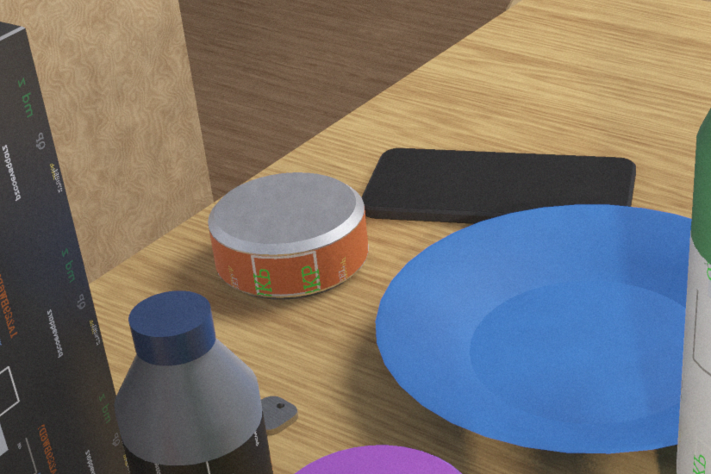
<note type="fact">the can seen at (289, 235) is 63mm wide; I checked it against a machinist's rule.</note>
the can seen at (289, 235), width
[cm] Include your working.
True size ≈ 6.3 cm (given)
No estimate is needed, so the answer is 6.3 cm.
